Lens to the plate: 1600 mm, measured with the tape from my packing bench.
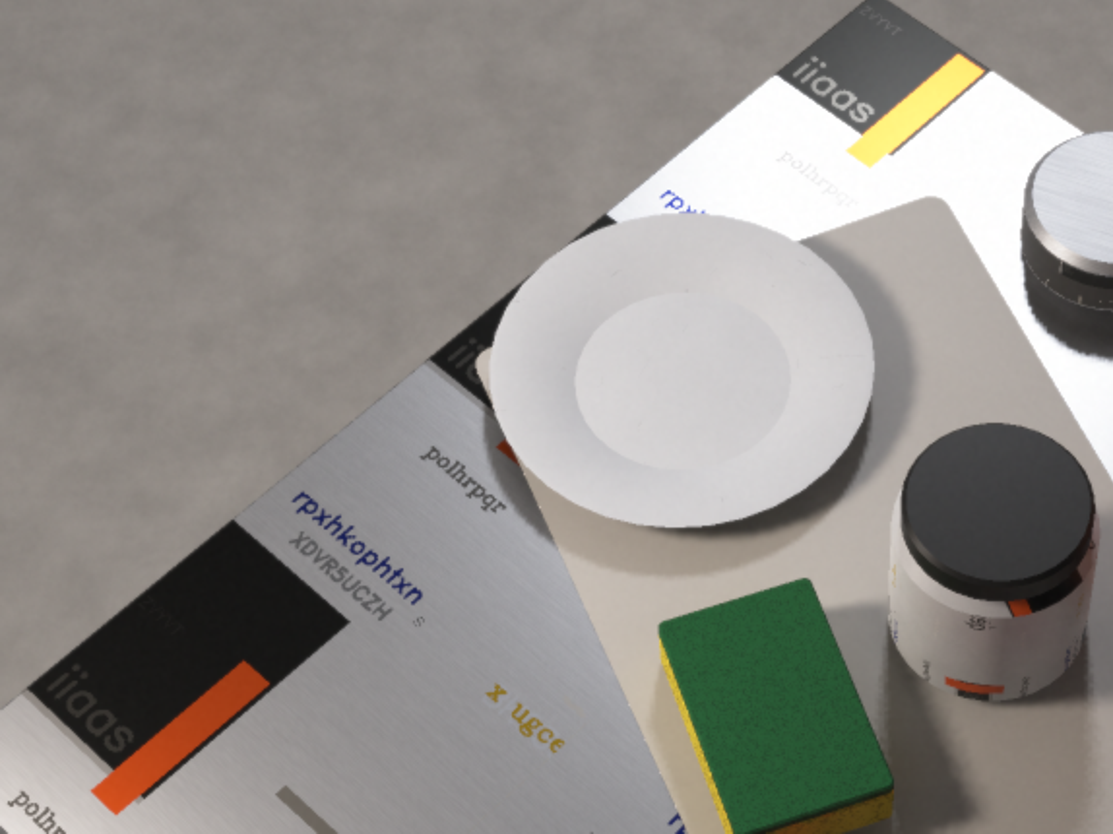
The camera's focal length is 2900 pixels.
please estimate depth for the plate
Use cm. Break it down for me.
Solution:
Depth ≈ 160.0 cm (as stated)
No estimate is needed, so the answer is 160.0 cm.
